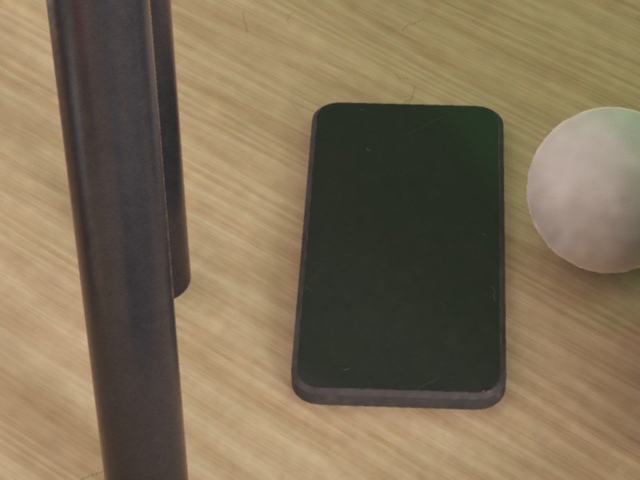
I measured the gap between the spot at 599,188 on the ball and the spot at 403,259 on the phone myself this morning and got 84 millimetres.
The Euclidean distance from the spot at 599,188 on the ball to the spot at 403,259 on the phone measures 84 millimetres.
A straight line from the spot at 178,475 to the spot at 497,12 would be 334 millimetres long.
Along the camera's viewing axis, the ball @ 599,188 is 815 millimetres out.
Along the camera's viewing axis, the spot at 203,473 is 788 millimetres out.
